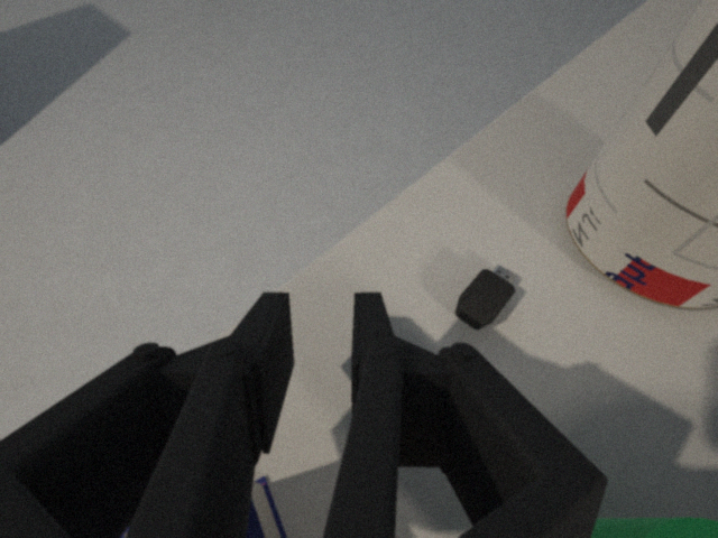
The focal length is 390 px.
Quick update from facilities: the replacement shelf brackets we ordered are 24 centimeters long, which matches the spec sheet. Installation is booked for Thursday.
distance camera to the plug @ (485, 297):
14.4 centimeters.
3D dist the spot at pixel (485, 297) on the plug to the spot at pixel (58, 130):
168 centimeters.
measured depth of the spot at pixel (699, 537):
7.5 centimeters.
